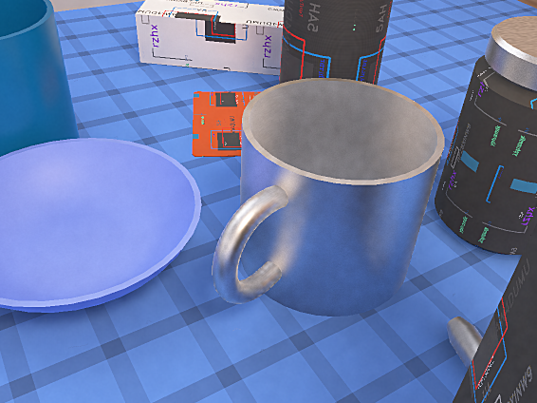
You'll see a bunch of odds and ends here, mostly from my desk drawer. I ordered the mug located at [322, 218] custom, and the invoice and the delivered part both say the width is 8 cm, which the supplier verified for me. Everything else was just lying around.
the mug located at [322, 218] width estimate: 8 cm
